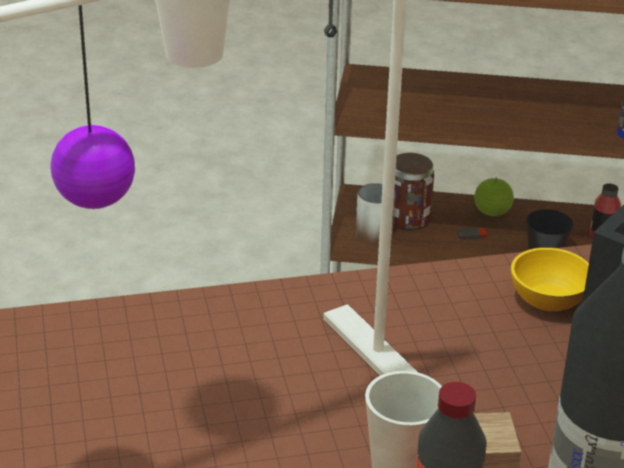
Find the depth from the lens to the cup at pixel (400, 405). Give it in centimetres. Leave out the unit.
124.7
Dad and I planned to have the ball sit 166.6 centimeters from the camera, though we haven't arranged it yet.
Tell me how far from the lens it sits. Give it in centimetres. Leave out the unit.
106.1
